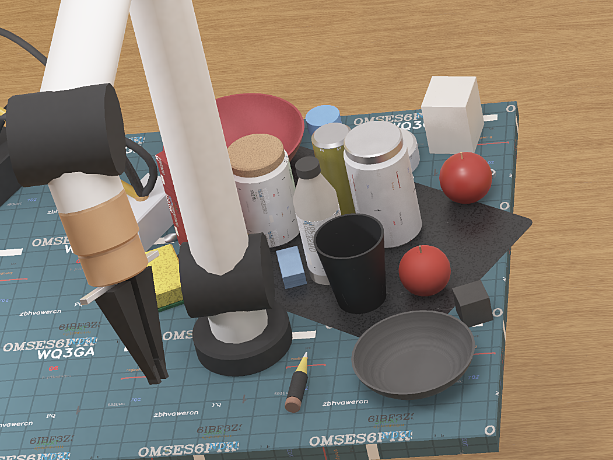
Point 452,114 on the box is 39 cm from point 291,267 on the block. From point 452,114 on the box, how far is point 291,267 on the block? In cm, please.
39 cm
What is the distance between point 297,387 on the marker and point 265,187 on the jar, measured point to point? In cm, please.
38 cm
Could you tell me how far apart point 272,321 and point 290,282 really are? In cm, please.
13 cm
